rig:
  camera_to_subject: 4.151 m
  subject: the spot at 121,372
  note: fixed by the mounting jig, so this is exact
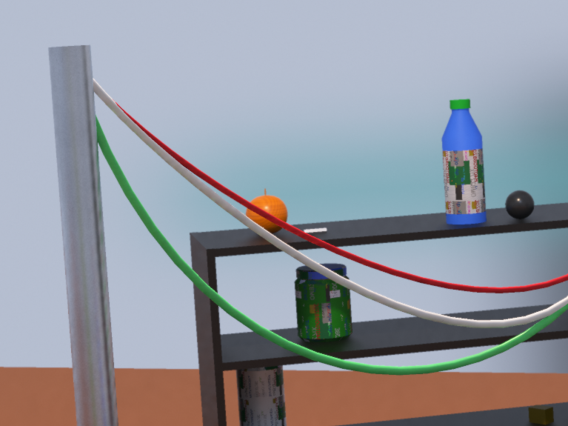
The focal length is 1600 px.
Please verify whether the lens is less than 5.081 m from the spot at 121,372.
Yes
